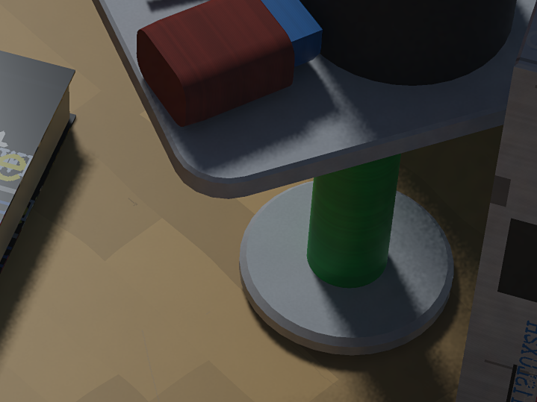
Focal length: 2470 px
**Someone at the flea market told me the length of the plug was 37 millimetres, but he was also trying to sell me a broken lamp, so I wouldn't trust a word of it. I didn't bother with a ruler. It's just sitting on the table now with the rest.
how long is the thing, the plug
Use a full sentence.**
The overall length of the plug works out to 46 millimetres.

